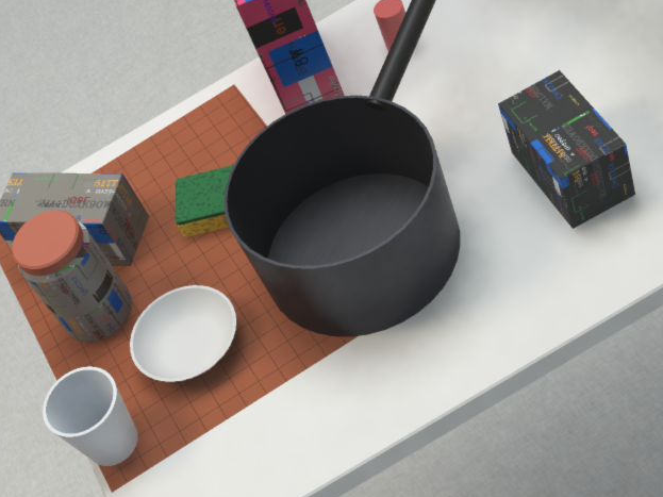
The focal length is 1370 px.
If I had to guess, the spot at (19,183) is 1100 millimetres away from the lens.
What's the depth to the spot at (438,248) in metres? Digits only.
1.25
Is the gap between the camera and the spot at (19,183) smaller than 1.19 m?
no
